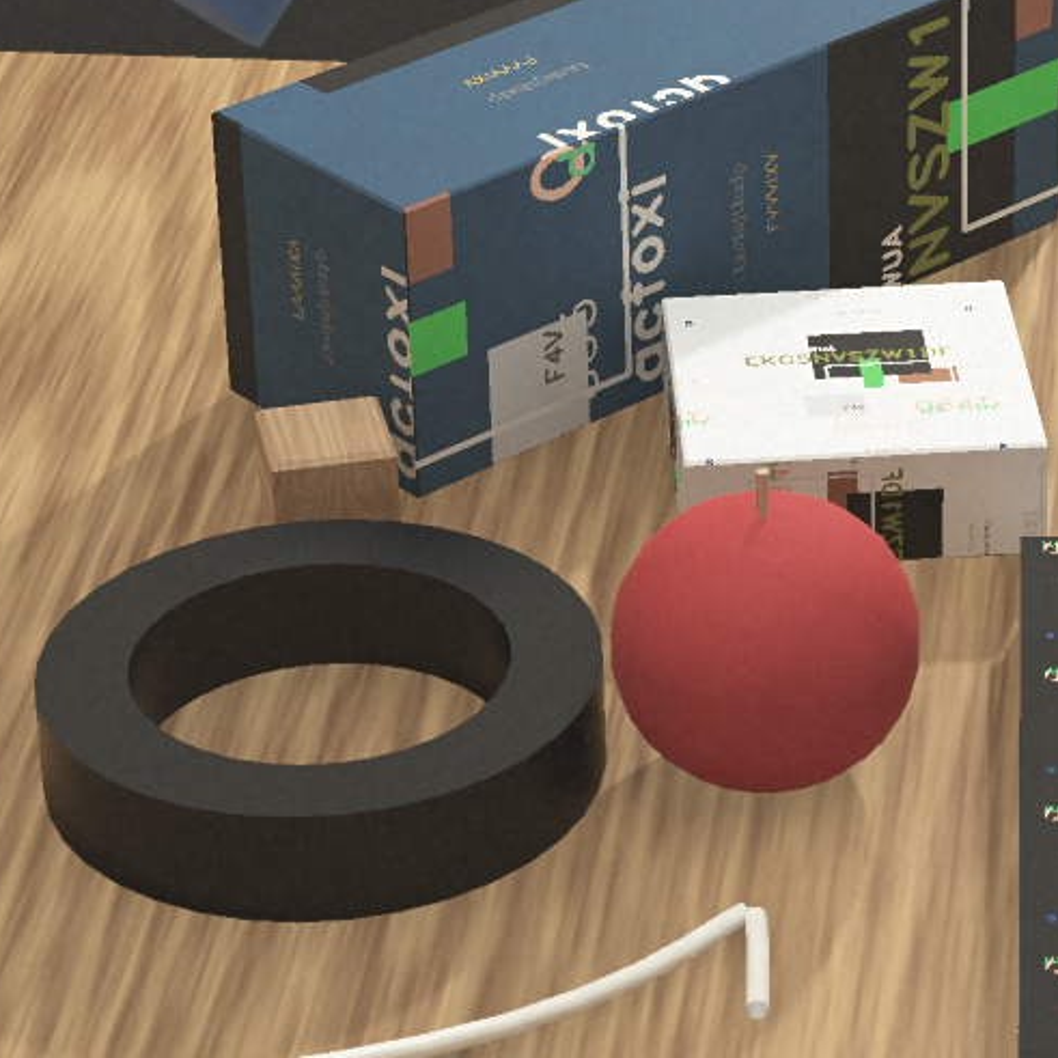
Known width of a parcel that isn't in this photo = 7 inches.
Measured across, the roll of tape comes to 4 inches.
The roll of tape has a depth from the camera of 39 inches.
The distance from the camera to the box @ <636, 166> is 45 inches.
